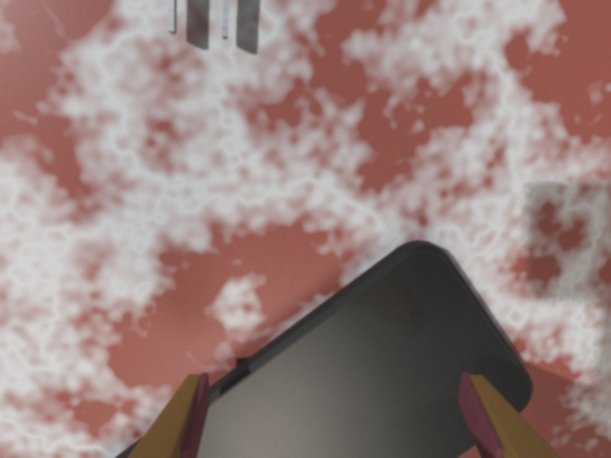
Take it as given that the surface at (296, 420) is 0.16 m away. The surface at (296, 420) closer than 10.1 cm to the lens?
No.
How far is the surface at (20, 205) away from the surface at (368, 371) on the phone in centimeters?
11 cm.
